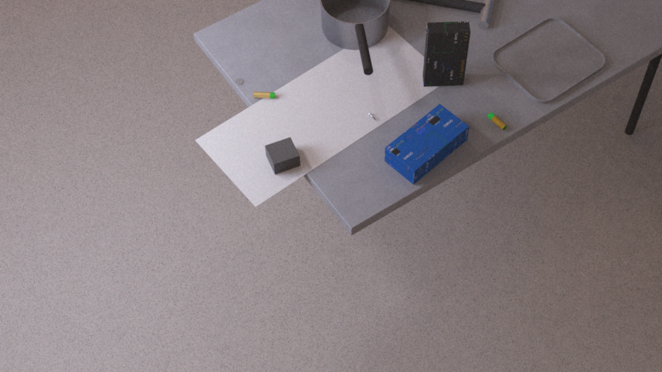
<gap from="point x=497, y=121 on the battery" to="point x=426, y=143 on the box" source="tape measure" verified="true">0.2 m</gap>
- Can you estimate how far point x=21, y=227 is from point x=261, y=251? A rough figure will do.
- around 0.8 m
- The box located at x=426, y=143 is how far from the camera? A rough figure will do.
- around 2.3 m
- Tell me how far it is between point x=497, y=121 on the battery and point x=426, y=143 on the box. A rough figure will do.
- 0.2 m
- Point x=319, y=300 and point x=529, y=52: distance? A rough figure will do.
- around 1 m
